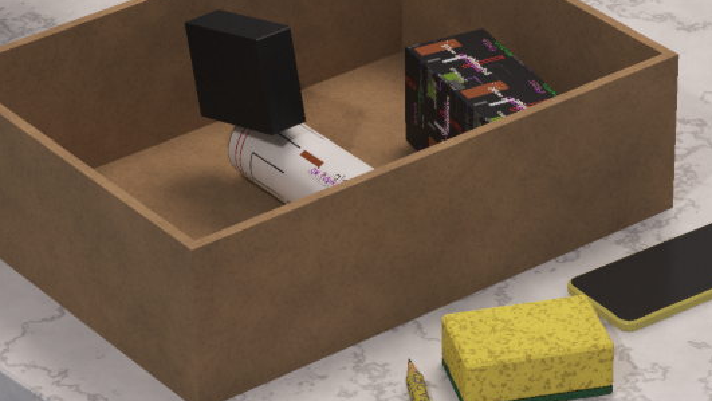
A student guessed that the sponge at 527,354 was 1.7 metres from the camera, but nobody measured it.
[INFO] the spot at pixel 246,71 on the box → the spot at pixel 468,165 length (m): 0.19
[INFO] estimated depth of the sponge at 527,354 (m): 2.12
